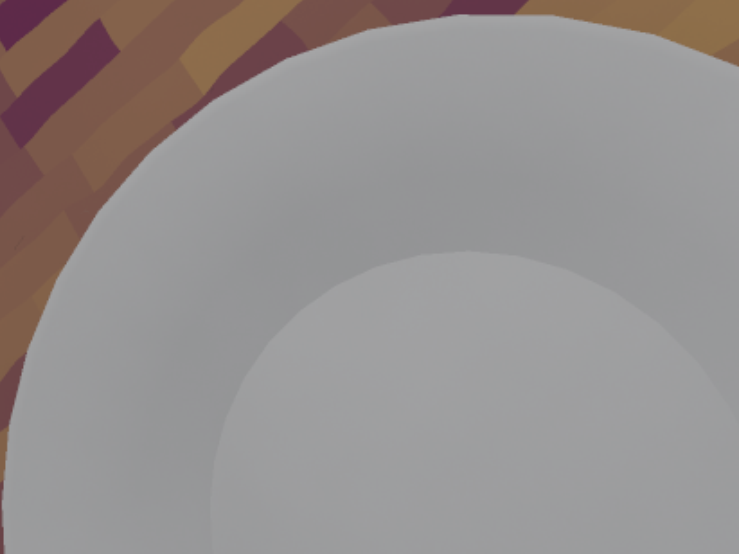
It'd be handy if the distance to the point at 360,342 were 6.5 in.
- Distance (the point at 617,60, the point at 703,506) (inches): 3.8
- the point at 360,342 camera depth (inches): 7.7
